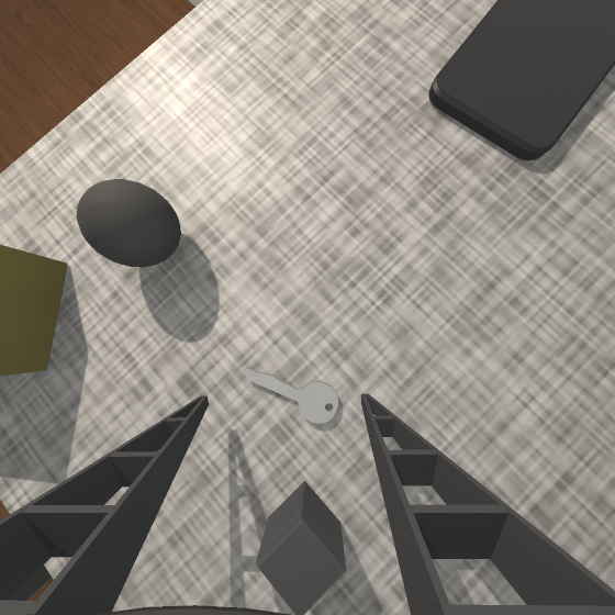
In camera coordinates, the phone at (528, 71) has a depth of 124mm.
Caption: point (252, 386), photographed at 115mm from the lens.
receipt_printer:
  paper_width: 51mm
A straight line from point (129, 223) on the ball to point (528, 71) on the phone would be 206mm long.
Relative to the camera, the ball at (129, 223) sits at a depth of 91mm.
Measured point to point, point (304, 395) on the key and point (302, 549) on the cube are 53mm apart.
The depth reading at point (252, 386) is 115mm.
